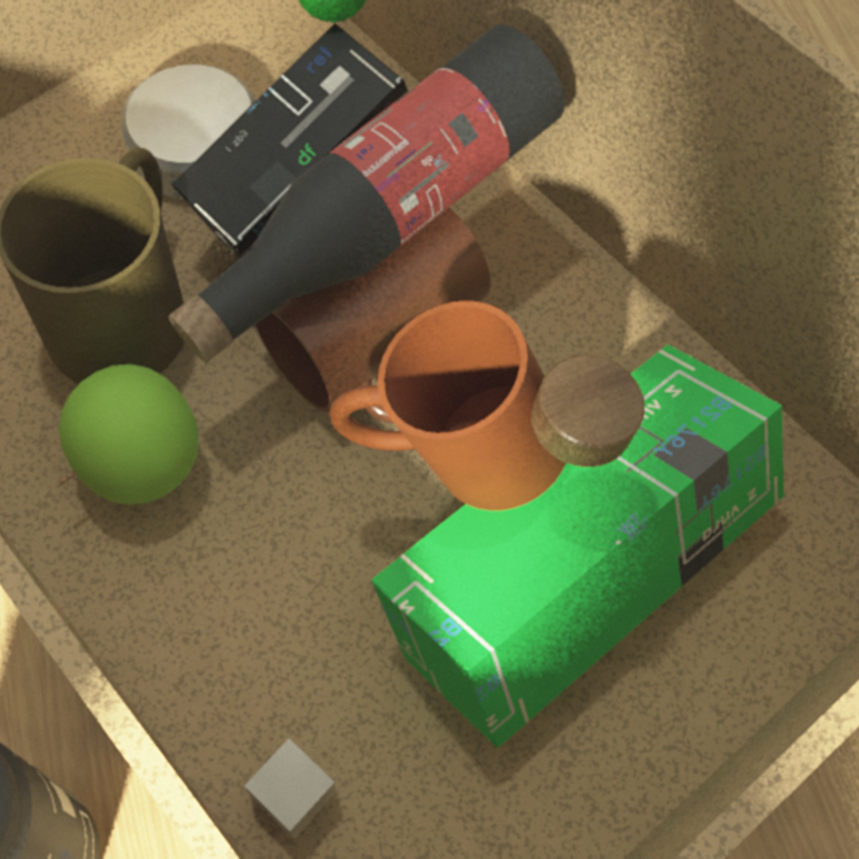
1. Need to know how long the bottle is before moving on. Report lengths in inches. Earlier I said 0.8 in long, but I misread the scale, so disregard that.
about 9.2 in
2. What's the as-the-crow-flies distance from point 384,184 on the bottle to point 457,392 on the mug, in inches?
about 4.3 in
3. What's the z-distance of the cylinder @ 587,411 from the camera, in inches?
about 19.5 in
